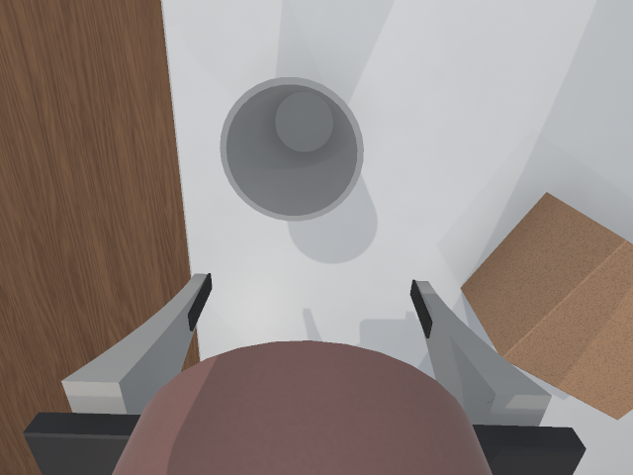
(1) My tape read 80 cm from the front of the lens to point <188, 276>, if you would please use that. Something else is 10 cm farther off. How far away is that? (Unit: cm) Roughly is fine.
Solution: Going by the figure you gave, it's 90 cm.
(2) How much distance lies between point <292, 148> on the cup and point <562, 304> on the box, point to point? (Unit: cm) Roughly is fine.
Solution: It comes to 15 cm.
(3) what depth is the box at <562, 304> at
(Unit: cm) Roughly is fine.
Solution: That's 17 cm.
